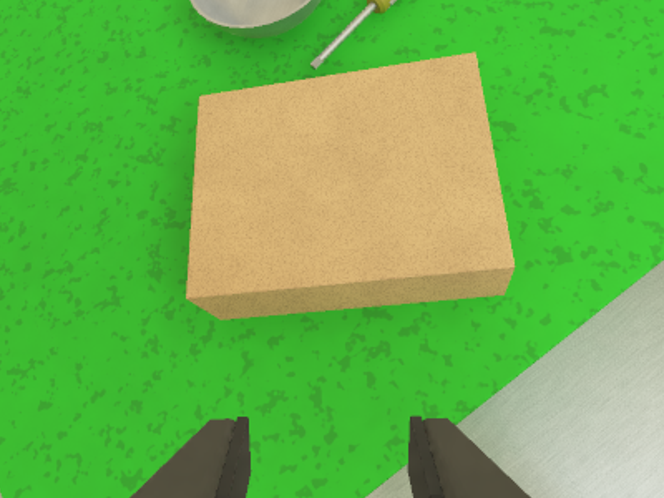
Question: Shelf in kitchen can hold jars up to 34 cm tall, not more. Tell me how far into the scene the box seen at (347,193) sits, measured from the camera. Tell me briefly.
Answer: That's 37.6 cm.

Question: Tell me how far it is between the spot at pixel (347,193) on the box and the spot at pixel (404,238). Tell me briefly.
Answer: About 5.2 cm, straight-line.

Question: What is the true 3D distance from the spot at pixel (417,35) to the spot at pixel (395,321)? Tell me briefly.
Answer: Straight line: 26.5 cm.

